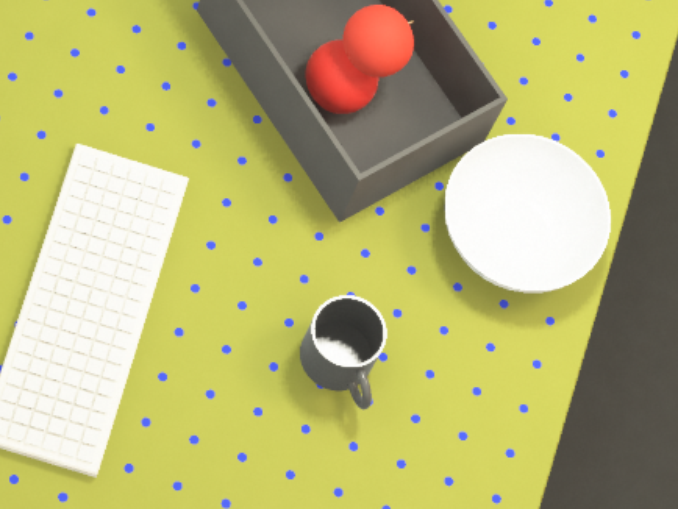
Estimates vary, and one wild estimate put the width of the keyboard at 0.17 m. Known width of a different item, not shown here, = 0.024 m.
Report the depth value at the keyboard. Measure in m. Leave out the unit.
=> 2.96
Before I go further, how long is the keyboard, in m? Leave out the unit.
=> 0.35
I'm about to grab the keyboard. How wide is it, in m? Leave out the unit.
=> 0.13
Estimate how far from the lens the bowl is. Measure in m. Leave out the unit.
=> 3.1
